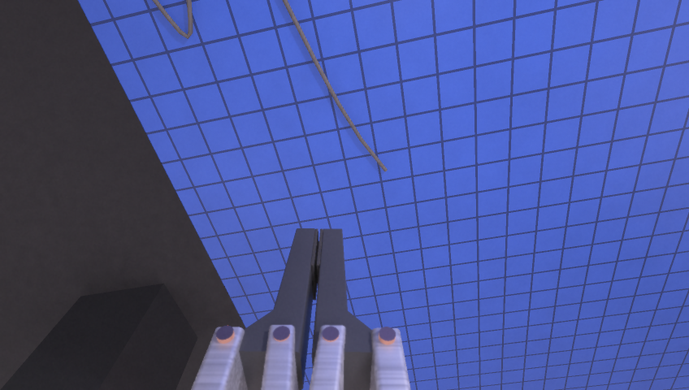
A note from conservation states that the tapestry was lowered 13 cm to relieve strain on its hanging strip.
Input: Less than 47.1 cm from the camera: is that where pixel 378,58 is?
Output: yes
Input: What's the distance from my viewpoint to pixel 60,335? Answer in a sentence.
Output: The range from the camera to pixel 60,335 is 158.6 cm.
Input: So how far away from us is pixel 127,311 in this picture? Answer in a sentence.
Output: Along the camera's viewing axis, pixel 127,311 is 163.5 cm out.
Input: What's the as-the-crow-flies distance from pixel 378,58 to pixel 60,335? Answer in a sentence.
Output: Pixel 378,58 and pixel 60,335 are 194.7 cm apart.
